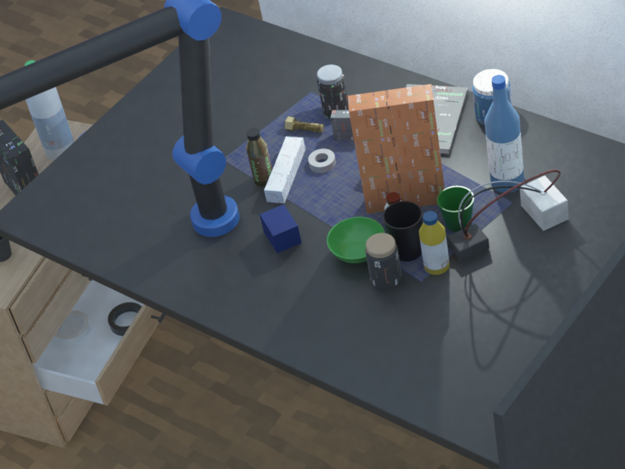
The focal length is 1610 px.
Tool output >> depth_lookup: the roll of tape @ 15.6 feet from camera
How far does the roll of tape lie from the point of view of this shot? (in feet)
It's 15.6 feet, as stated.
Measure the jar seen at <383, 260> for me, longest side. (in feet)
It's 0.5 feet long.
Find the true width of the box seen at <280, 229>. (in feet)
0.3 feet
